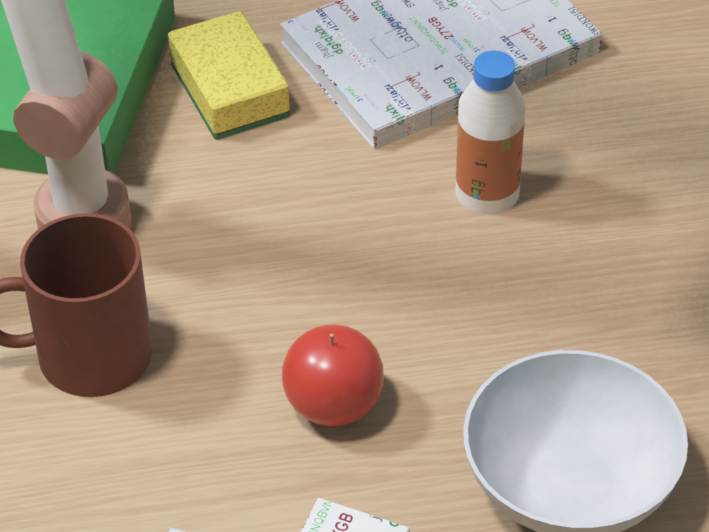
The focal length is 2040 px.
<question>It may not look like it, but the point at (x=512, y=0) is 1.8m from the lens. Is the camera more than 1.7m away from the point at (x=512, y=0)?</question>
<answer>Yes.</answer>
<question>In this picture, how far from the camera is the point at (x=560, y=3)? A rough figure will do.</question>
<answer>1.8m.</answer>
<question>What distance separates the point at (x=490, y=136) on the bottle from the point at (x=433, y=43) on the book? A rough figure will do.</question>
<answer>0.2m.</answer>
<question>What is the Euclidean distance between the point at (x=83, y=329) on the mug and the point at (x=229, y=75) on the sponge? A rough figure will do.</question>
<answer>0.3m.</answer>
